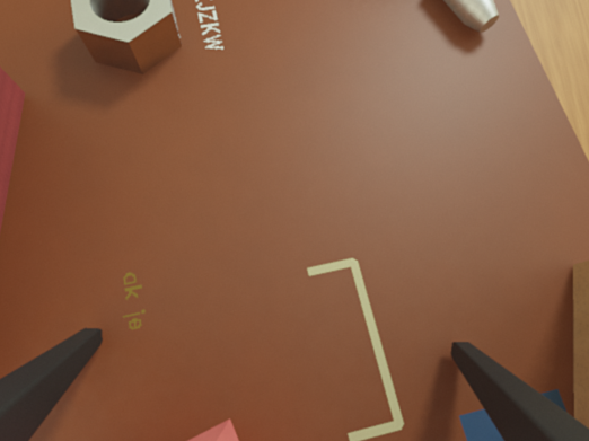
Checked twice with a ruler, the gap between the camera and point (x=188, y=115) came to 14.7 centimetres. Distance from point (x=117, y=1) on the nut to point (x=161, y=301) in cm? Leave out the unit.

11.1

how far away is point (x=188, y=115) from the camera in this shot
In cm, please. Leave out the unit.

14.7

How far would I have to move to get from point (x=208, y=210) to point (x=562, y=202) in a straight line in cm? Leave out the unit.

12.1

